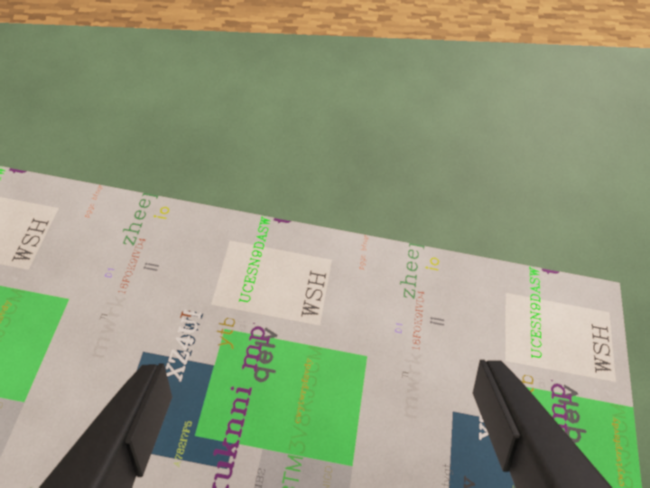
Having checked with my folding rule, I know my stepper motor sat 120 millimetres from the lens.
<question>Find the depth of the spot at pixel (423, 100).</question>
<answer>243 millimetres</answer>
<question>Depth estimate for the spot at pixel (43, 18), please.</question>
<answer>1169 millimetres</answer>
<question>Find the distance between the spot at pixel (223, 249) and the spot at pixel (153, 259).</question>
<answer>30 millimetres</answer>
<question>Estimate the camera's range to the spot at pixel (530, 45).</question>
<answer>266 millimetres</answer>
